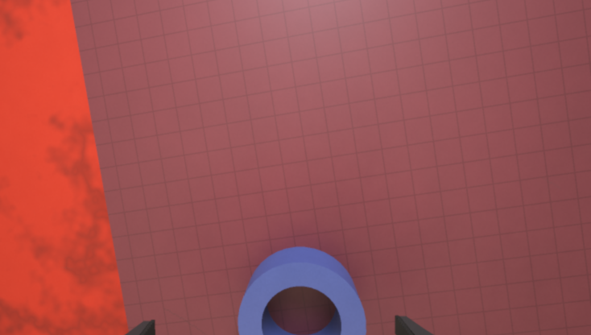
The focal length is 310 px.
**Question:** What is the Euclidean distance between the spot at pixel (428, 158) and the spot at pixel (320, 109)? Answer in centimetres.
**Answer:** Roughly 5.2 centimeters in a straight line.

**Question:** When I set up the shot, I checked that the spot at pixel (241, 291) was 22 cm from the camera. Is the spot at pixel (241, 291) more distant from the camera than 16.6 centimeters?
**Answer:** Yes

